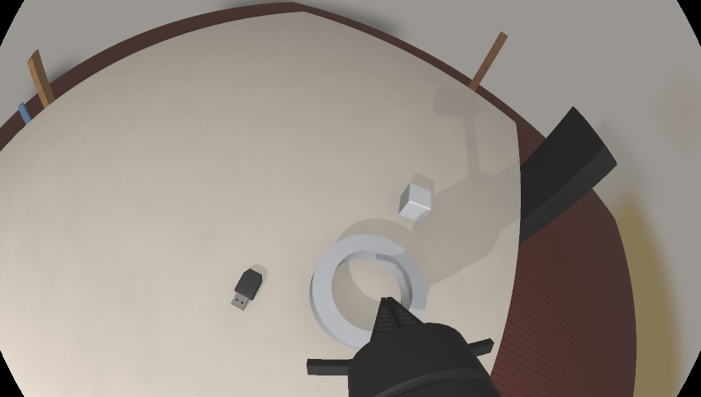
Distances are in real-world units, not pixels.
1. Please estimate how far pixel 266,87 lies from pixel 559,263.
That's roughly 233.1 cm.
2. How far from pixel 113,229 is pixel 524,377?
Looks like 172.7 cm.
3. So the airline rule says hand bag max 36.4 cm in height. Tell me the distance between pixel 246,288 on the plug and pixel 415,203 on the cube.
Around 19.4 cm.
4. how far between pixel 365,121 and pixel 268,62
About 26.6 cm apart.
